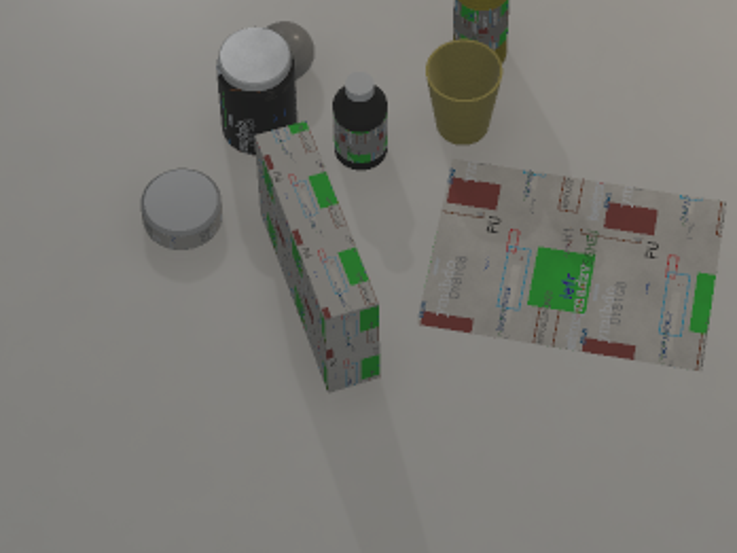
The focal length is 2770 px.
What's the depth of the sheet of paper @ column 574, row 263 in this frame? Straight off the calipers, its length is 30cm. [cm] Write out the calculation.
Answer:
Real size = 30.0 cm (given)
Opposite edges: (434, 242), (712, 286)
Size in pixels = sqrt((712 - 434)^2 + (286 - 242)^2) = 281 px
Depth = focal length * real size / size in pixels = 2770 * 30.0 / 281 = 295.7 cm
